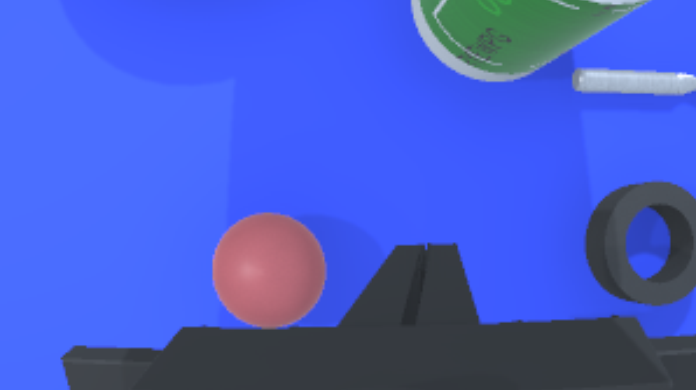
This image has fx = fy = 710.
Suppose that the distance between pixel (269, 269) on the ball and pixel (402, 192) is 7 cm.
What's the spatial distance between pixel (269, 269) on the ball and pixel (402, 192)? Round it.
7 cm.
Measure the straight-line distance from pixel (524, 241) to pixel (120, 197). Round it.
16 cm.
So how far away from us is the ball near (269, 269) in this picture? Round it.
23 cm.
